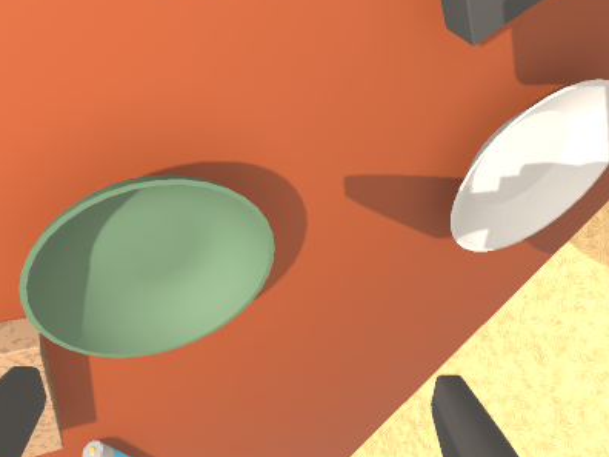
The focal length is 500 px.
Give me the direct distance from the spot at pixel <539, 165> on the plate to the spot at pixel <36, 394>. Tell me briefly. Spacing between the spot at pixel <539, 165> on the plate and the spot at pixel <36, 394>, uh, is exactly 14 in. 14 in, as you mentioned.
